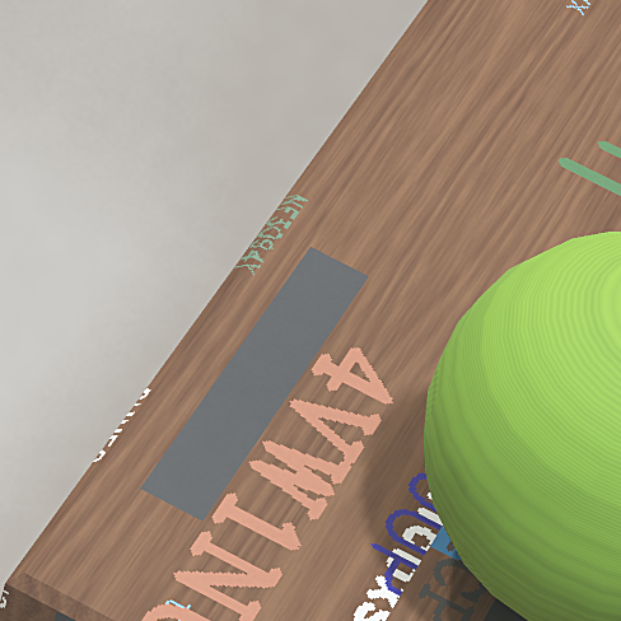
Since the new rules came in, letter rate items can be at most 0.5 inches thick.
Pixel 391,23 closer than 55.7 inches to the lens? no
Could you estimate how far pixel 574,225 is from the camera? 23.5 inches
